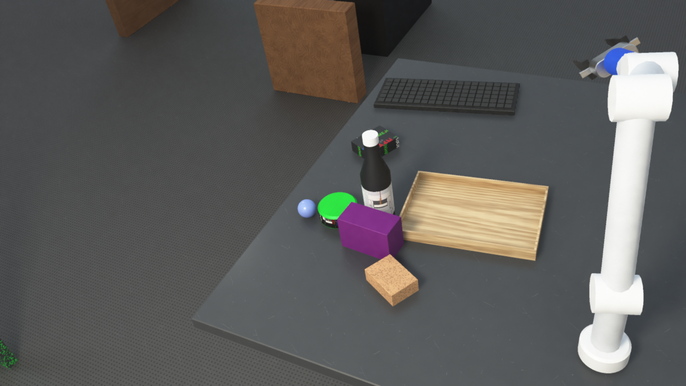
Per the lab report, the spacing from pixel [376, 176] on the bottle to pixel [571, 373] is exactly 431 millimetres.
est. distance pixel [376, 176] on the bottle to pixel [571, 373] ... 431 millimetres
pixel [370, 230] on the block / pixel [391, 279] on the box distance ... 93 millimetres
